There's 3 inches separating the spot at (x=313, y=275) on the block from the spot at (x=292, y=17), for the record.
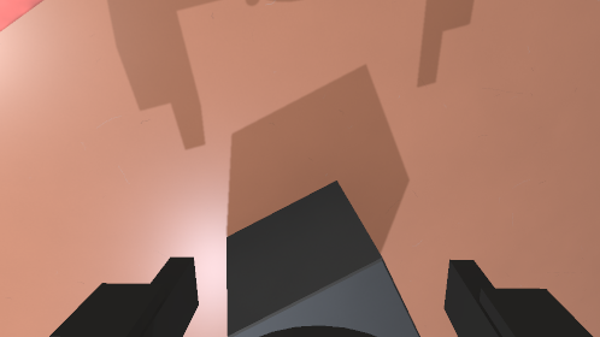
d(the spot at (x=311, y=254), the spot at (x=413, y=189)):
2 inches
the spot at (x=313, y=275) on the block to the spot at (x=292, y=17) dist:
3 inches
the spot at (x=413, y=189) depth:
6 inches
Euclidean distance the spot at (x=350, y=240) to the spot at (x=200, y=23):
3 inches
